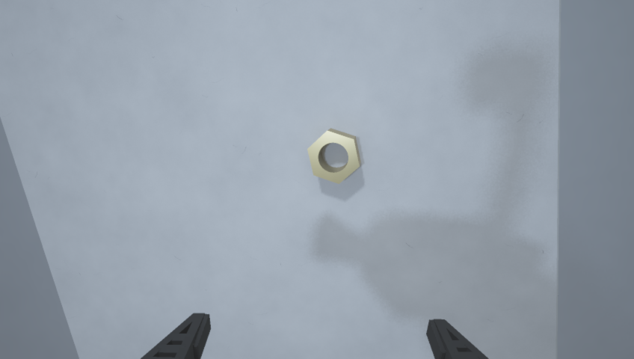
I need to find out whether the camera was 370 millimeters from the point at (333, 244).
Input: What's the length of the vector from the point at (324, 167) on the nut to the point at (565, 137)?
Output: Close to 867 millimeters.
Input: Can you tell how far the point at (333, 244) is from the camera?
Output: Around 329 millimeters.
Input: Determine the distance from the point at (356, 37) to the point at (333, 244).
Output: It comes to 178 millimeters.
